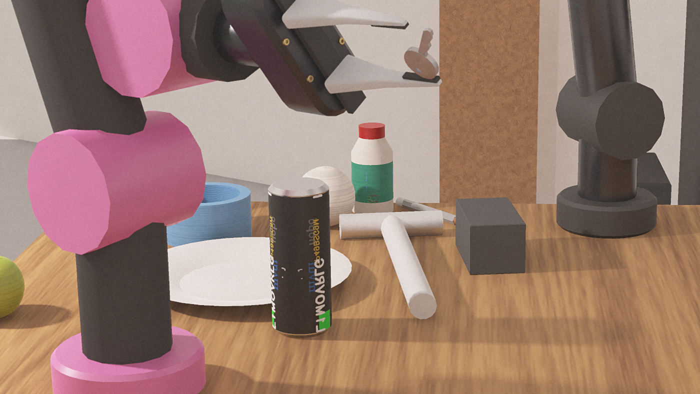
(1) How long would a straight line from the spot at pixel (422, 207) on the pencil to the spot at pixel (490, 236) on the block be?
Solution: Looks like 23 cm.
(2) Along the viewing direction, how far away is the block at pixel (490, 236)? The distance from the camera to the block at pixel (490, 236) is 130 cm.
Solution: Using the given value, 130 cm.
